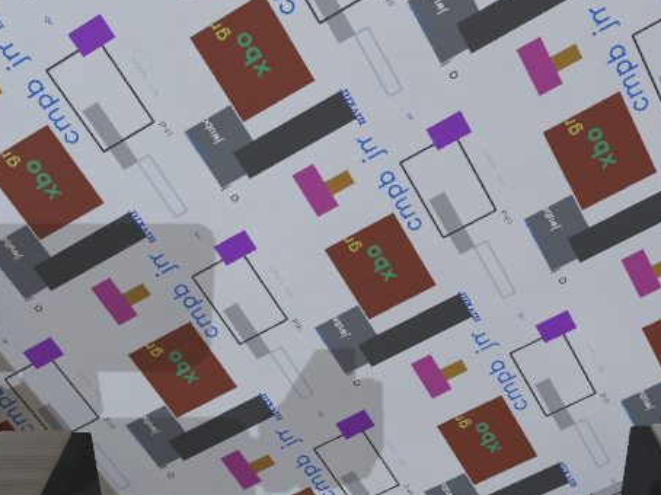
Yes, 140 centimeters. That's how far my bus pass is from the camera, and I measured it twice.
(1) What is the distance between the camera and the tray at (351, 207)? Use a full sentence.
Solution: The camera is separated from the tray at (351, 207) by 24 centimeters.
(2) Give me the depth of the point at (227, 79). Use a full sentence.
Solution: The distance between the lens and the point at (227, 79) is 22.7 centimeters.
